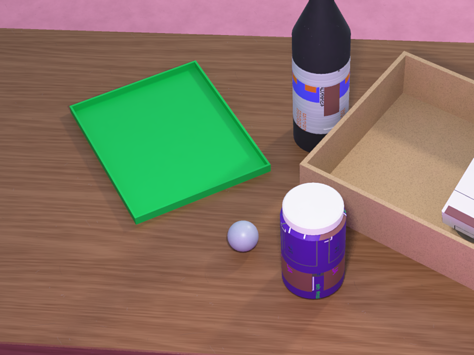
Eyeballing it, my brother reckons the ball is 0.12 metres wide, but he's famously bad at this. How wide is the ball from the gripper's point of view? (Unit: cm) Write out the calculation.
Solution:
Distance ≈ 151.3 cm
Edges: (227, 235), (258, 235)
Size in the image = 258 - 227 = 31 px
Focal length ≈ 1190 px
Actual size = distance · size in the image / focal length = 151.3 · 31 / 1190 = 3.9 cm
